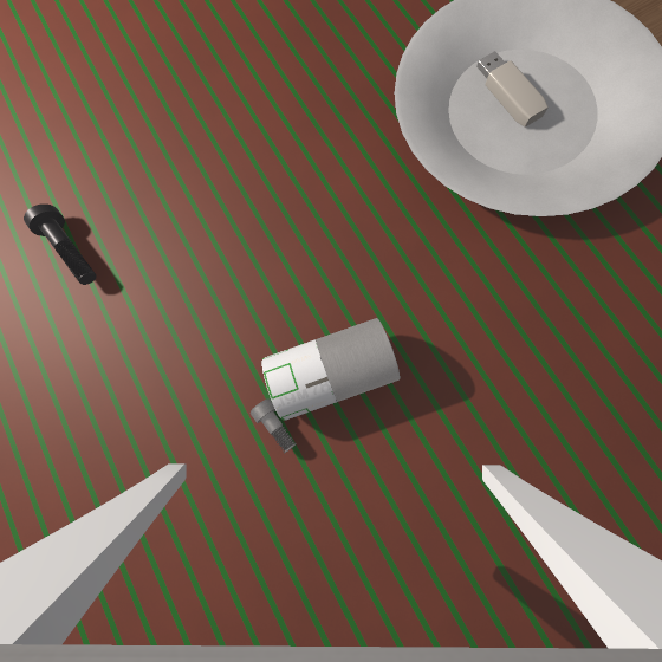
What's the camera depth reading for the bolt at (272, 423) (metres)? about 0.205 meters
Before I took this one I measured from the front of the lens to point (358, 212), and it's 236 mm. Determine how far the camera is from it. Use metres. 0.236 meters
